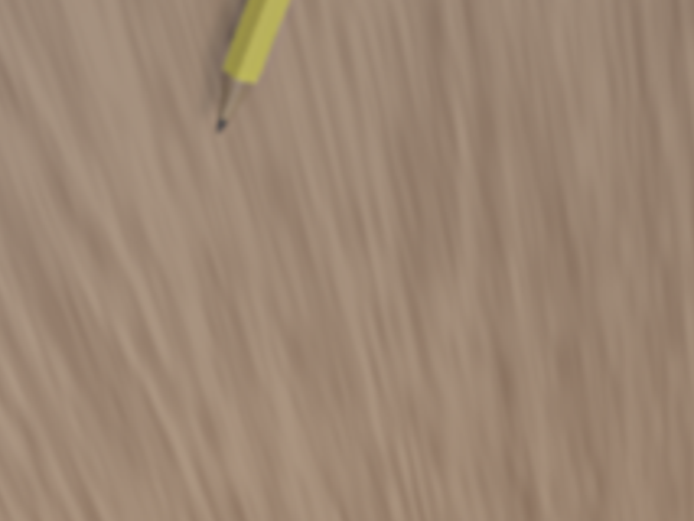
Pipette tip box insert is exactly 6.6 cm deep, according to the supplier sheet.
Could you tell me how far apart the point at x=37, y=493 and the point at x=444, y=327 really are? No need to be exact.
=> approximately 13 cm
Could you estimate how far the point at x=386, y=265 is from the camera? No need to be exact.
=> approximately 55 cm
